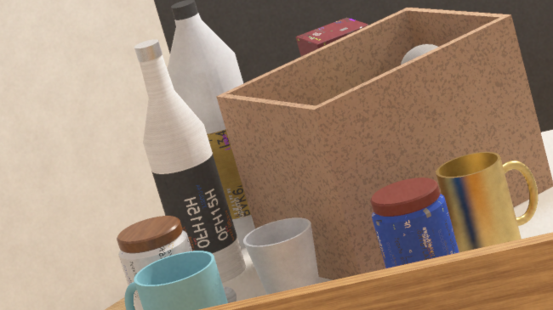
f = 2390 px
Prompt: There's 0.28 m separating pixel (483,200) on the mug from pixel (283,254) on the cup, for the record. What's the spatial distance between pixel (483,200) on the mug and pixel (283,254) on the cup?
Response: 0.28 m

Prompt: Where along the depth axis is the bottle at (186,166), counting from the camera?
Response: approximately 3.43 m

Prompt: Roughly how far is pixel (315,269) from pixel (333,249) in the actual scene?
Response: approximately 0.07 m

